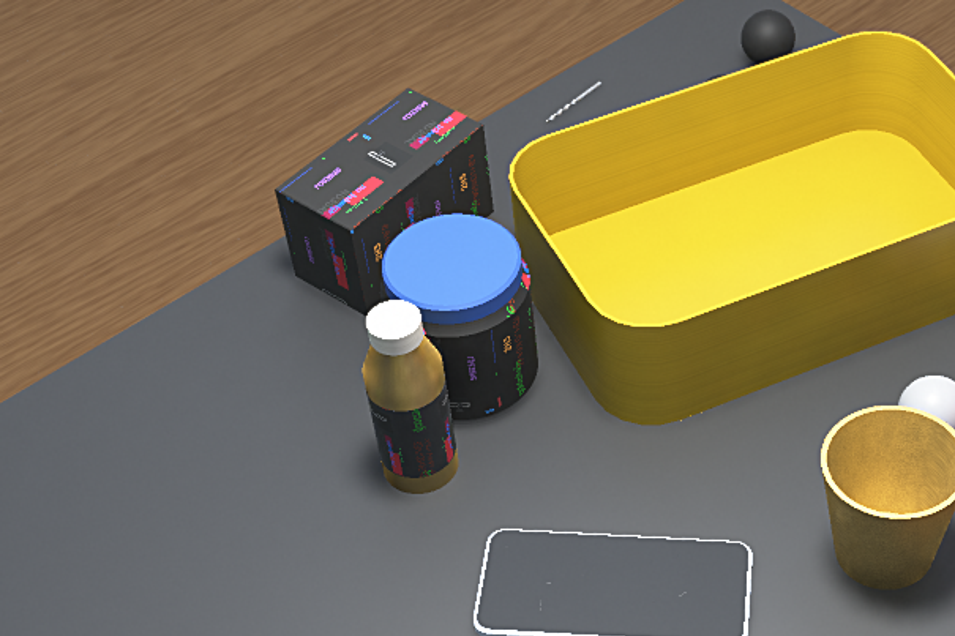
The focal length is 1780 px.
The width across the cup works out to 76 mm.
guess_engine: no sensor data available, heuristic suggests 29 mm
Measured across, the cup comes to 76 mm.
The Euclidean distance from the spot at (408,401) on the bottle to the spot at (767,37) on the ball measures 453 mm.
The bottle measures 43 mm across.
